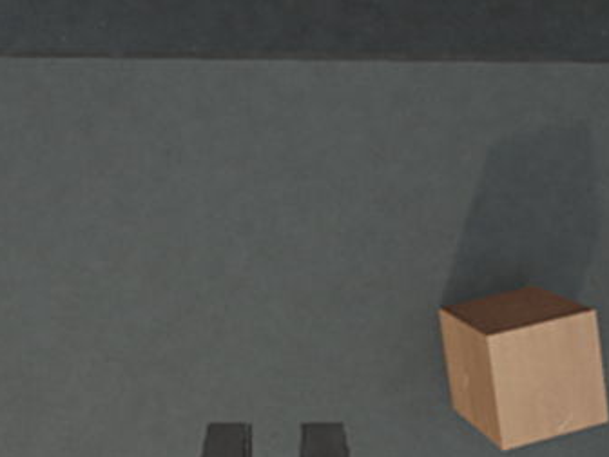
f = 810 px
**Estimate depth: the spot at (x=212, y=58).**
18.8 cm

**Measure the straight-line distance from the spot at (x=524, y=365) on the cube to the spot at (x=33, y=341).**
11.3 cm

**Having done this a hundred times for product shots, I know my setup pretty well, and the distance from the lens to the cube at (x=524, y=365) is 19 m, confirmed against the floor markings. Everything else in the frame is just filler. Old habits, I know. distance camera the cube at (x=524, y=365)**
About 18.7 cm, going by the photo. Is 19 m a typo?

